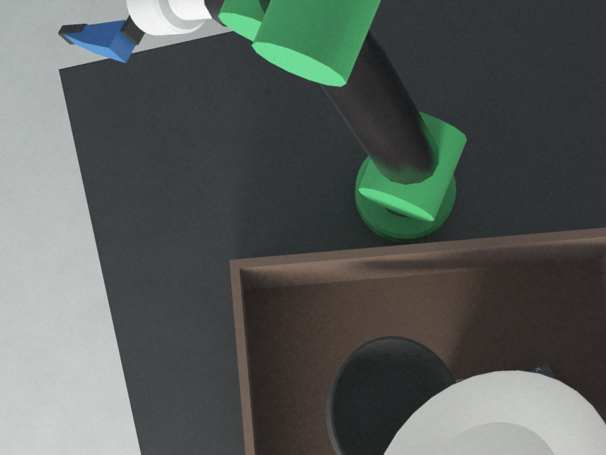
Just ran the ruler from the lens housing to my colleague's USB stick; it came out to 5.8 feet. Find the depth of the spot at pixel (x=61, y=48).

10.5 feet

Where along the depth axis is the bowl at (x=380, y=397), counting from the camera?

7.2 feet

